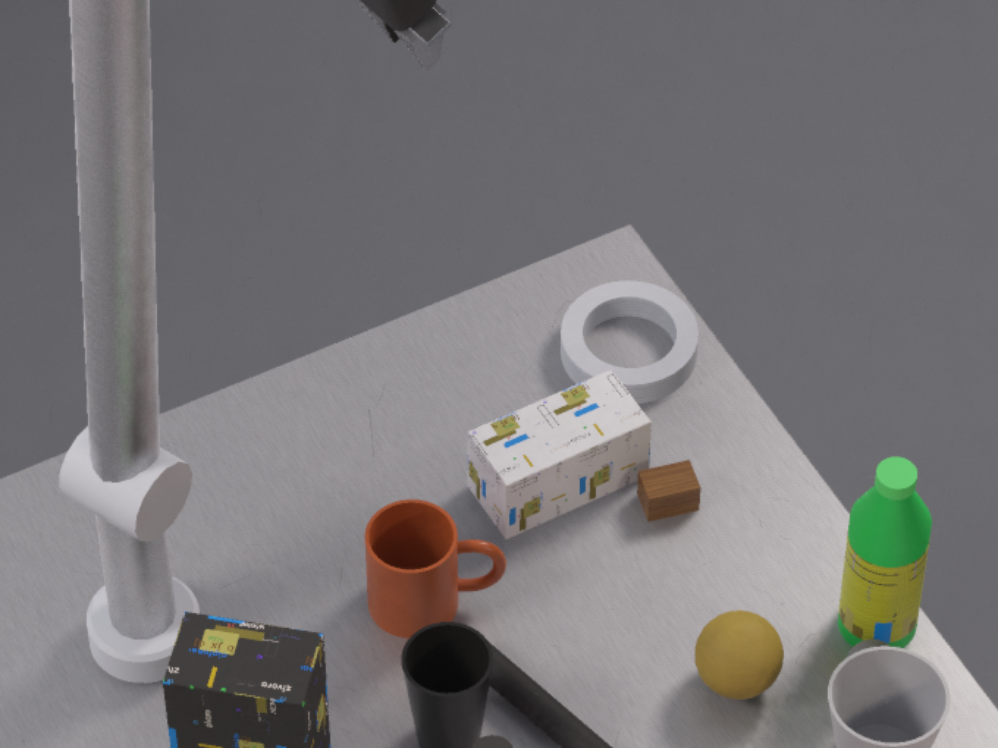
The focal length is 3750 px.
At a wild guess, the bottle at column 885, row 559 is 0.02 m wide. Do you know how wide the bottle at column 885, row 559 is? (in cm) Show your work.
Distance from the camera ~ 277.4 cm
Edge pixels: (845, 547), (927, 558)
Size in pixels = sqrt((927 - 845)**2 + (558 - 547)**2) = 83 px
True size = distance from the camera * size in pixels / focal length = 277.4 * 83 / 3750 = 6.1 cm
